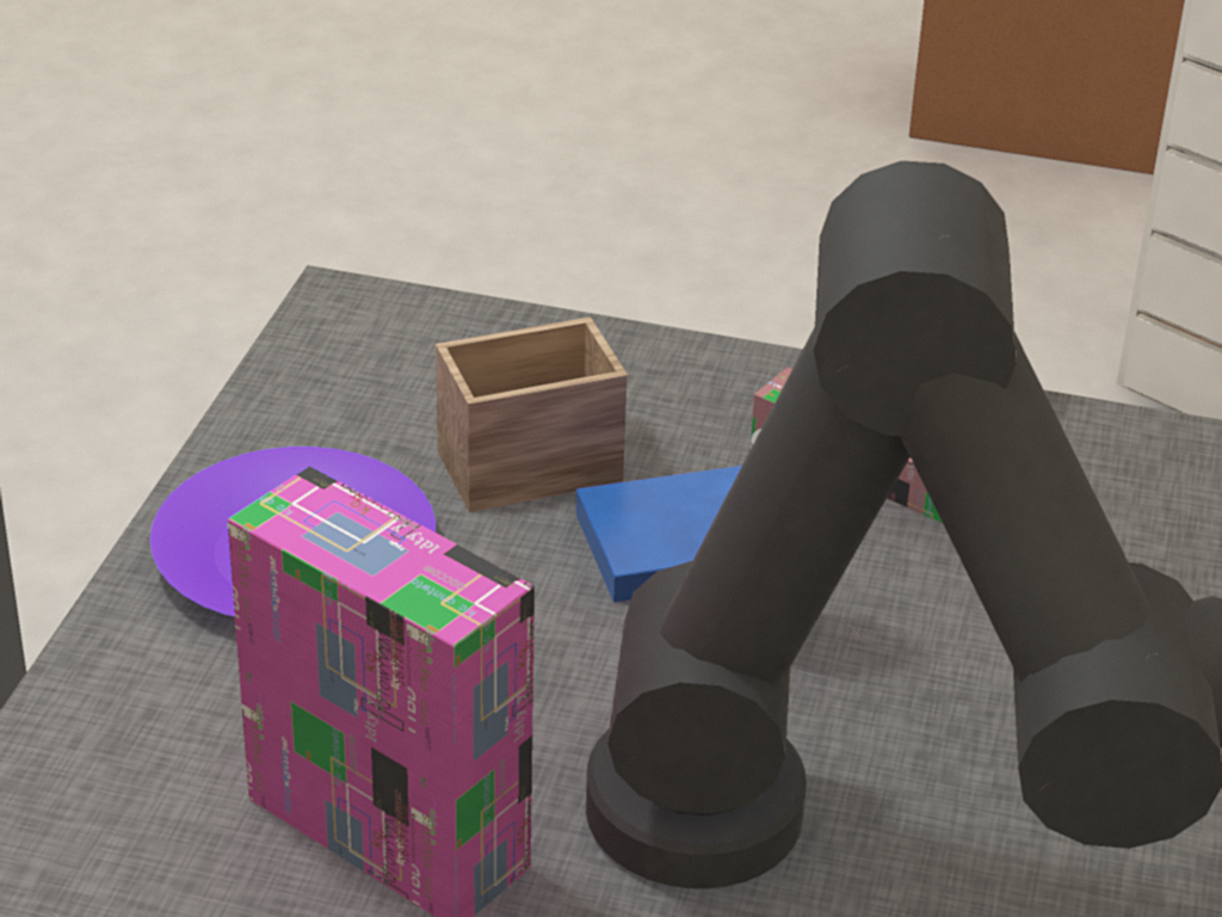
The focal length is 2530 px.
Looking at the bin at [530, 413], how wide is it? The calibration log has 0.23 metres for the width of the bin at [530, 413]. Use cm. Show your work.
Actual size ≈ 23.0 cm (your figure)
No estimate is needed, so the answer is 23.0 cm.
